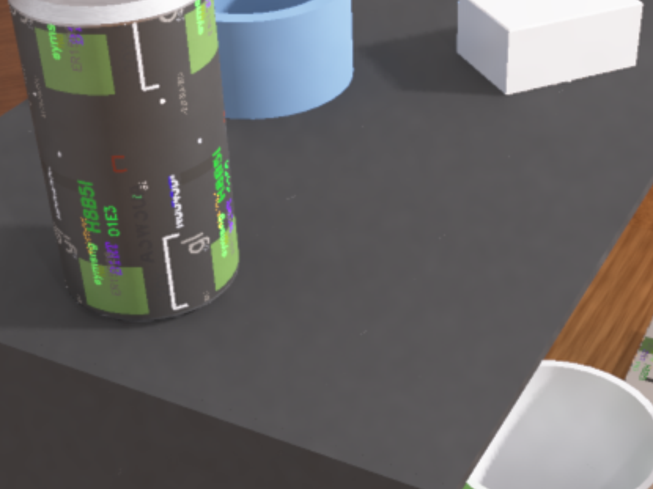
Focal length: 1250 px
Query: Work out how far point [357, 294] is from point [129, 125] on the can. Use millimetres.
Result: 111
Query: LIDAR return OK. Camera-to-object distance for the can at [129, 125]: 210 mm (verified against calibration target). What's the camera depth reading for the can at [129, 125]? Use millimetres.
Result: 210
